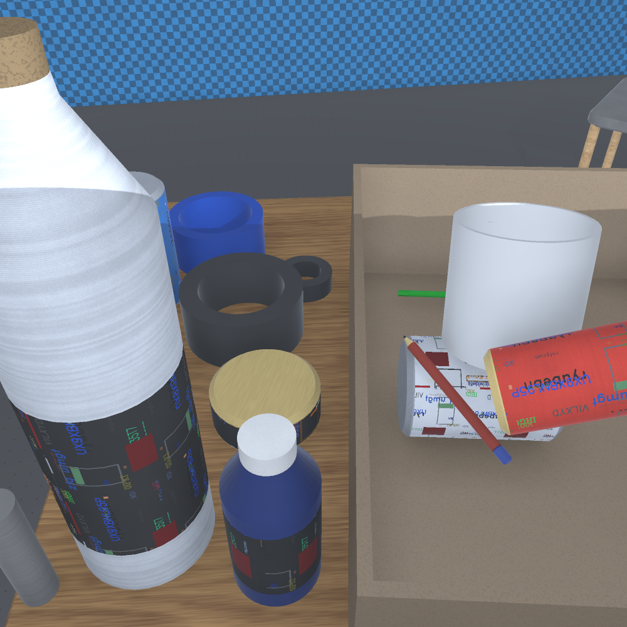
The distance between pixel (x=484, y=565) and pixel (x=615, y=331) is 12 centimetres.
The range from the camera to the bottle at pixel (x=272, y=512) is 22.5 centimetres.
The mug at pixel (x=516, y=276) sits 26.6 centimetres from the camera.
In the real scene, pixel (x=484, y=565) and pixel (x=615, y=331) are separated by 12 centimetres, point to point.
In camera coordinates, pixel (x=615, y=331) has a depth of 24.8 centimetres.
